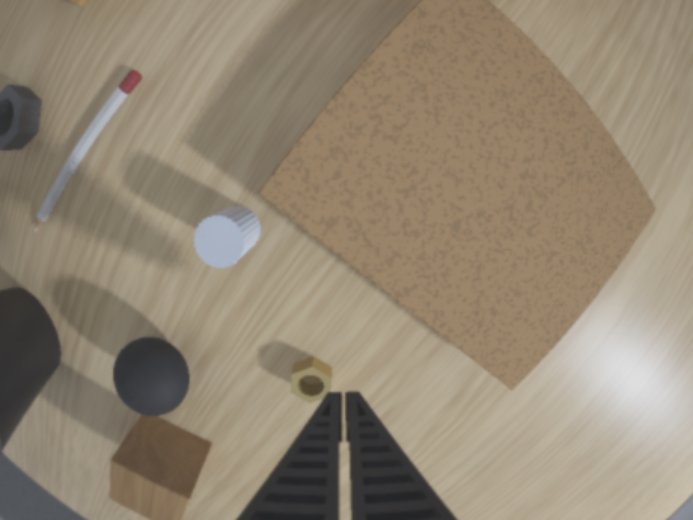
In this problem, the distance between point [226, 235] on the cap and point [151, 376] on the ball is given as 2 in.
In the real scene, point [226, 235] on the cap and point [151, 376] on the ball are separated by 2 in, point to point.
